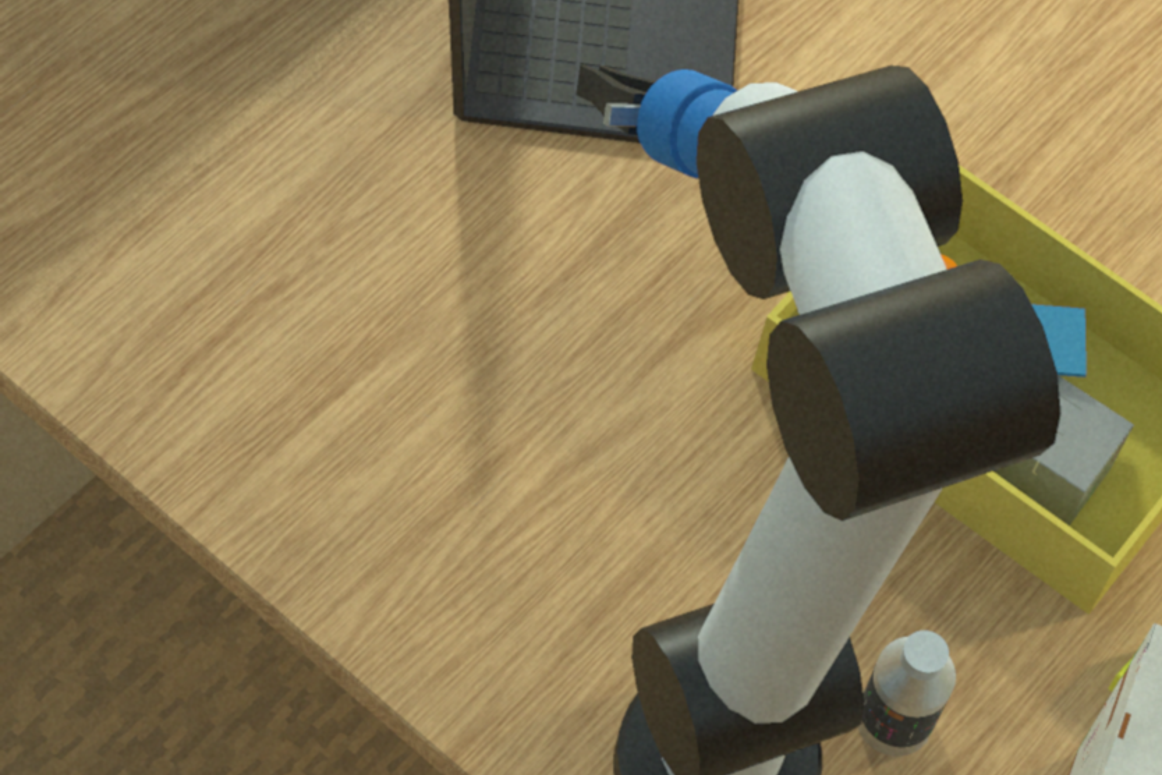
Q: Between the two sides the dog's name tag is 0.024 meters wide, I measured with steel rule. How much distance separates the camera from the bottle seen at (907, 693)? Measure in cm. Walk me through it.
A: Physical size ≈ 5.2 cm
Edges: (871, 674), (942, 710)
Size in pixels = √((942 − 871)² + (710 − 674)²) = 80 px
Focal length ≈ 3180 px
Distance = focal length × physical size ÷ size in pixels = 3180 × 5.2 ÷ 80 = 206.7 cm
